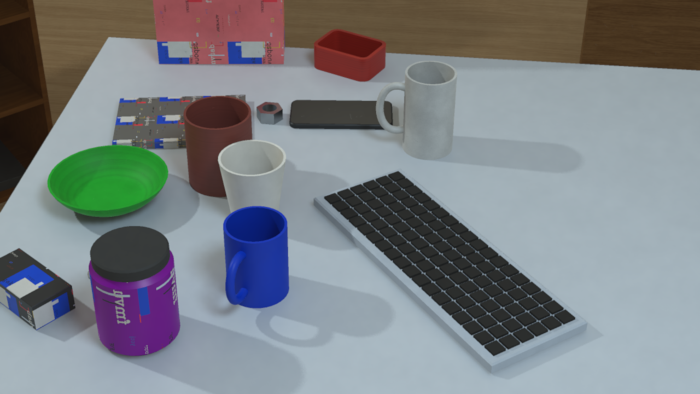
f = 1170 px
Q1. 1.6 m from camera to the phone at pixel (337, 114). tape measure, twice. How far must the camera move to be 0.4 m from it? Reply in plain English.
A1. That comes to 1.2 m.

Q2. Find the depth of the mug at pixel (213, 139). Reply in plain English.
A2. The depth is 1.4 m.

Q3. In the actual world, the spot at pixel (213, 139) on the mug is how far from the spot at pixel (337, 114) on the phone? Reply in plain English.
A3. I get 0.25 m.

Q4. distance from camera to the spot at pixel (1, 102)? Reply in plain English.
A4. It's 2.51 m away.

